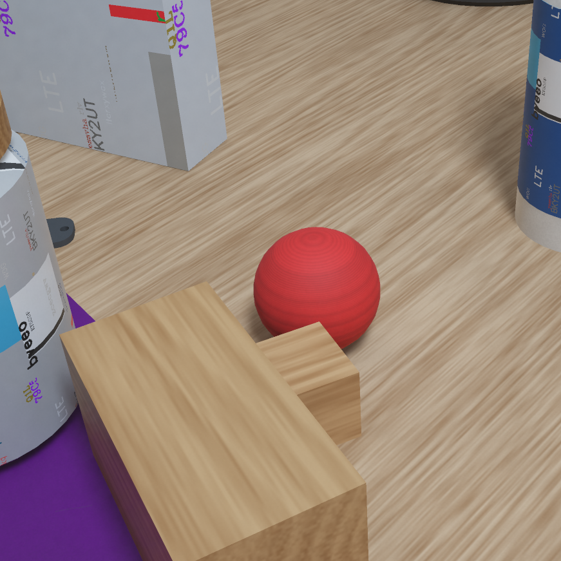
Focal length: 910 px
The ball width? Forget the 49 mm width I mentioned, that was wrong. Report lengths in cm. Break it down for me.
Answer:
Depth ≈ 29.9 cm
Endpoints: (255, 274), (380, 296)
Apparent span = sqrt((380 - 255)^2 + (296 - 274)^2) = 127 px
Real span = depth * apparent span / focal length = 29.9 * 127 / 910 = 4.2 cm
